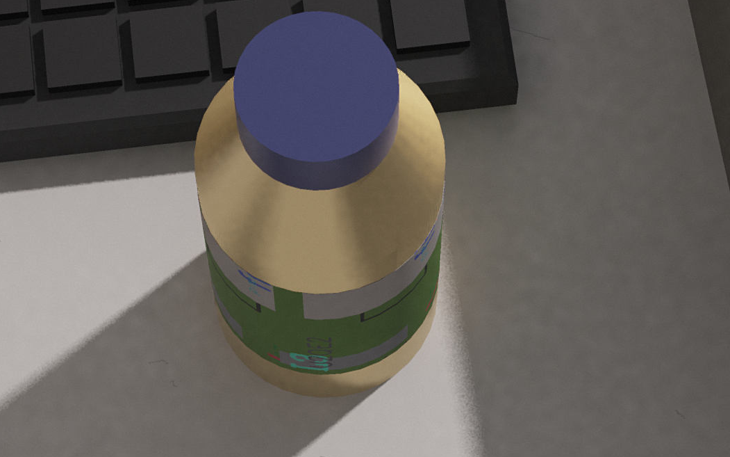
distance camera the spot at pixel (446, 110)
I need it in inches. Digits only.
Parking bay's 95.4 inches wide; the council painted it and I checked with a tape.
23.5
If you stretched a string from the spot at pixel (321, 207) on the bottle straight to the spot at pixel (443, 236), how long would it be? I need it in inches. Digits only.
3.7
